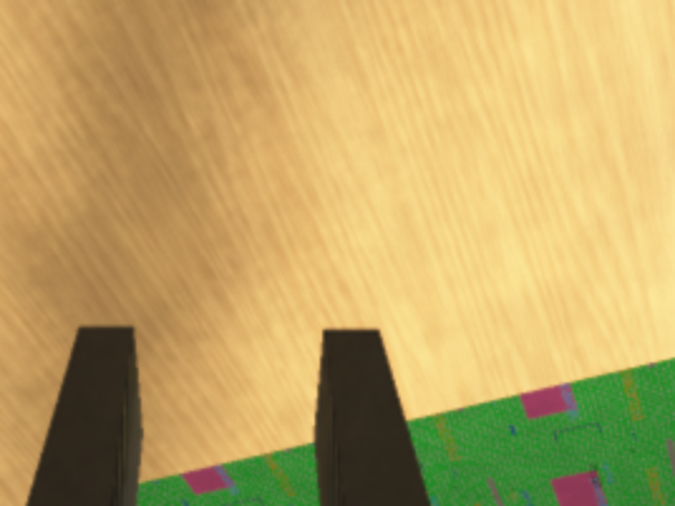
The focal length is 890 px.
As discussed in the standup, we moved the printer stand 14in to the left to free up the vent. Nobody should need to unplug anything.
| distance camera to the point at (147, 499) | 79in |
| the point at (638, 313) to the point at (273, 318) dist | 6in |
